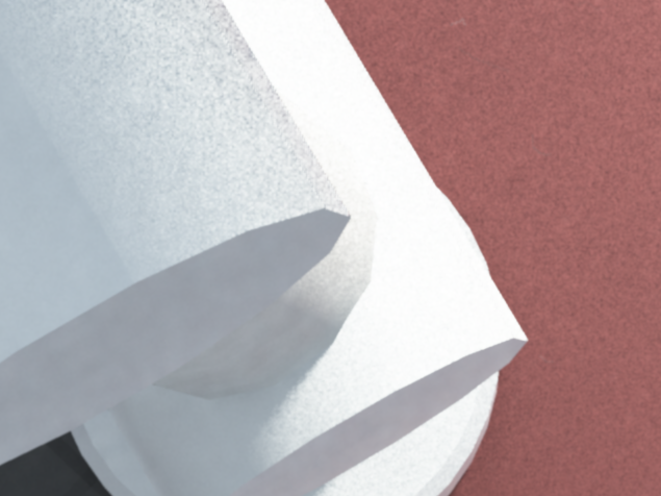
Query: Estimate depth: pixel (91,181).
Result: Looks like 0.551 meters.
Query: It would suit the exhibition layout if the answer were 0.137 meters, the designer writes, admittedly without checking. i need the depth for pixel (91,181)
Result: Depth: 0.551 meters.
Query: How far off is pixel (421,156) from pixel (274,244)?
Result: About 0.459 meters apart.
